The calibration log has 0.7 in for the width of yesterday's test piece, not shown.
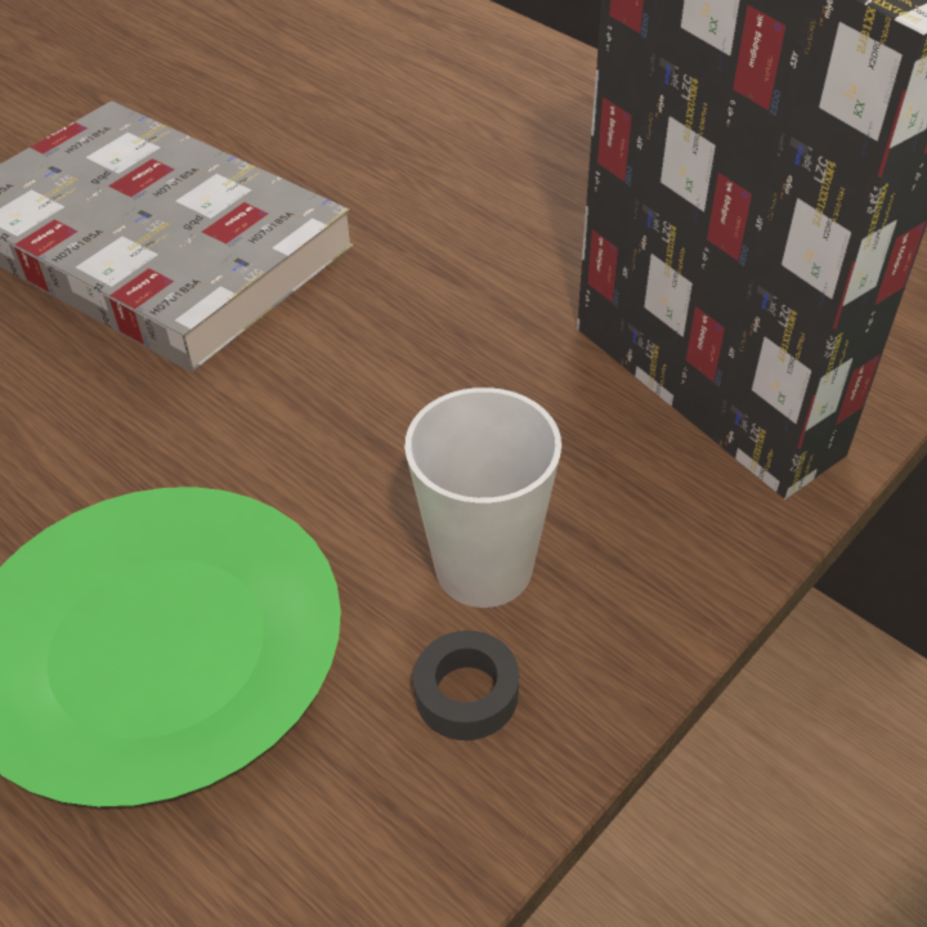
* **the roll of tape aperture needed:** 2.1 in
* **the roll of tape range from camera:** 22.7 in
